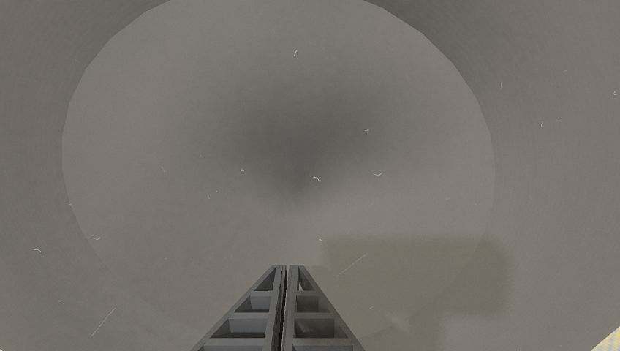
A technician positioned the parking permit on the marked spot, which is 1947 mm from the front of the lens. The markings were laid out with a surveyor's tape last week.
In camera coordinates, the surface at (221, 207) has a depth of 135 mm.
